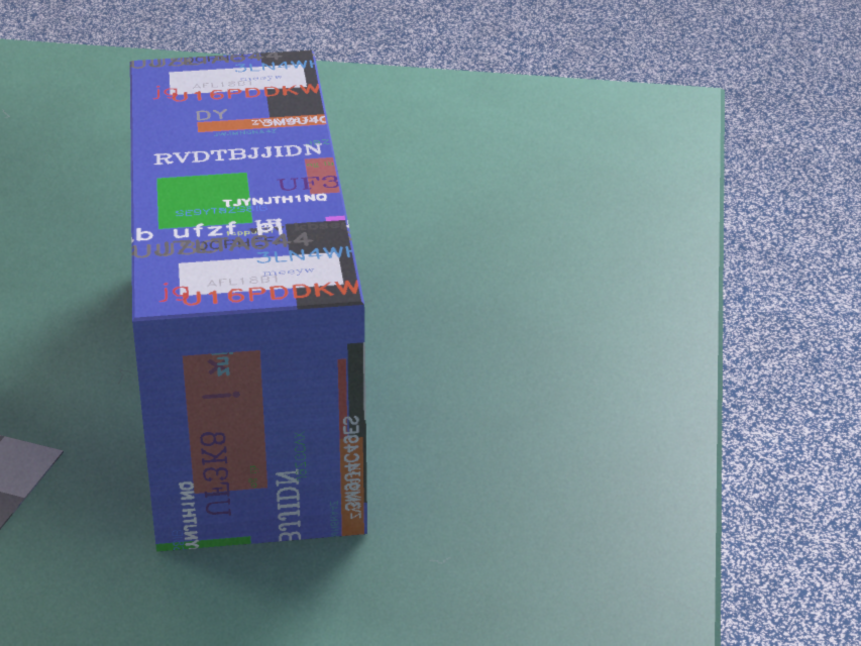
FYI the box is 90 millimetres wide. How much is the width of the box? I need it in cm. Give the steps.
True span ≈ 9.0 cm (as stated)
So the width is 9.0 cm.
